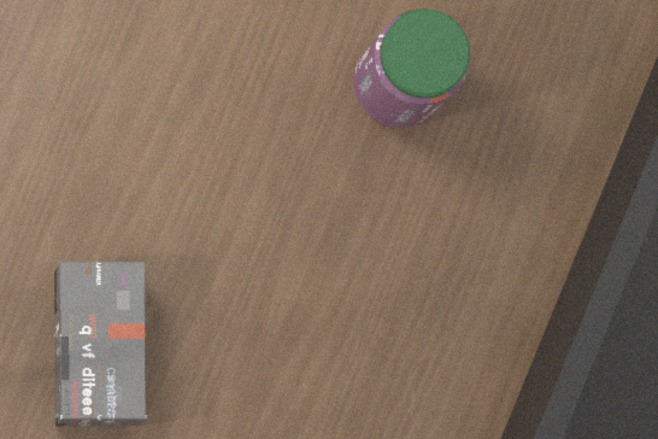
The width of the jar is 0.07 meters.
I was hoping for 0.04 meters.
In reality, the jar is 0.07 meters wide.
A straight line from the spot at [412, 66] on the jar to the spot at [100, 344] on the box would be 0.32 meters long.
